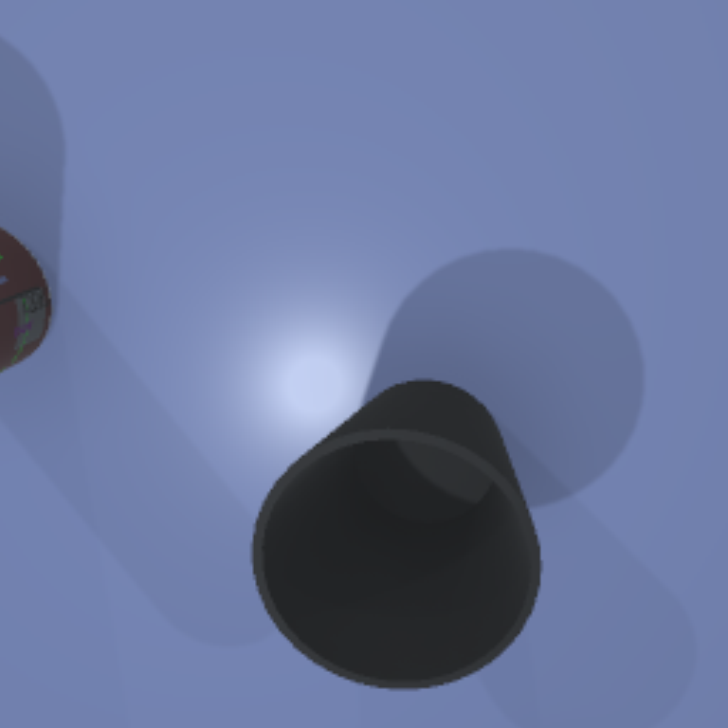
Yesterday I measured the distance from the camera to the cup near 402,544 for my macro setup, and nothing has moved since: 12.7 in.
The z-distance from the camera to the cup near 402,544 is 12.7 in.
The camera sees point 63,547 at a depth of 14.3 in.
